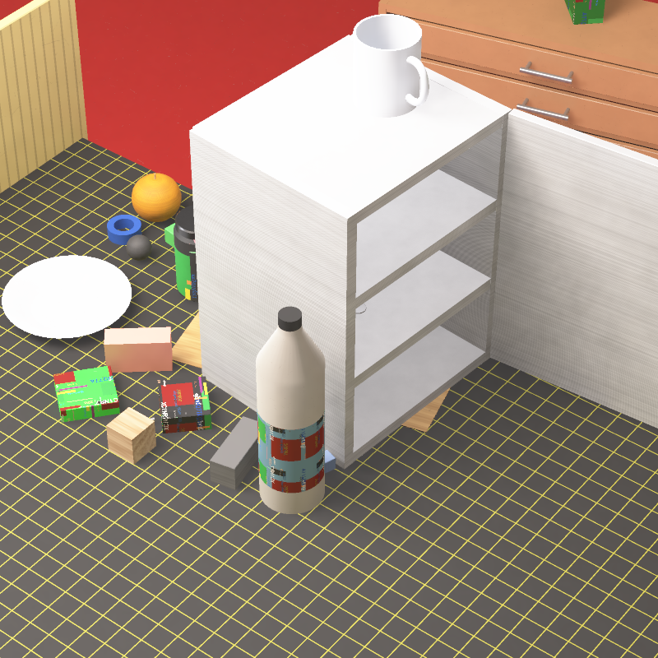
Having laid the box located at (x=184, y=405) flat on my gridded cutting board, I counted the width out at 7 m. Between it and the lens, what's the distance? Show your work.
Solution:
7 m can't be right, so I'll go by the picture.
Physical span ≈ 6.7 cm
Edge pixels: (160, 407), (209, 402)
Apparent span = sqrt((209 - 160)^2 + (407 - 402)^2) = 49 px
Focal length ≈ 1950 px
Depth = focal length * physical span / apparent span = 1950 * 6.7 / 49 = 266.6 cm
